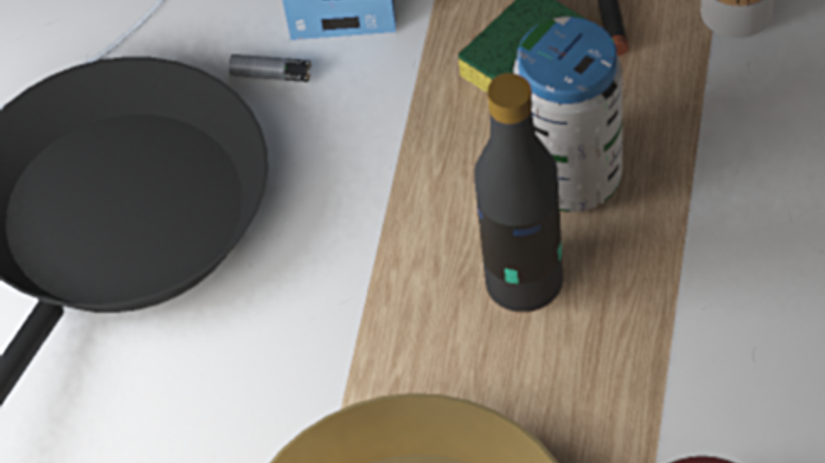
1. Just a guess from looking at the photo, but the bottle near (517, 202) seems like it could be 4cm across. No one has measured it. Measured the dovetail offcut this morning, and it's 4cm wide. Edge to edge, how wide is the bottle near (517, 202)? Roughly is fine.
6cm
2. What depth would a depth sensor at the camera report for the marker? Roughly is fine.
170cm
